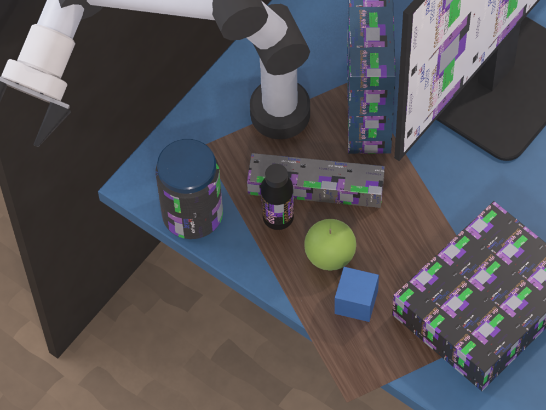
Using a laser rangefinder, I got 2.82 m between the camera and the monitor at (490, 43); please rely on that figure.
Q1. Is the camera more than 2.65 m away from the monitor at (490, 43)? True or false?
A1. True

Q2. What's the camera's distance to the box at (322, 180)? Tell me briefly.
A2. The camera is 2.9 m from the box at (322, 180).

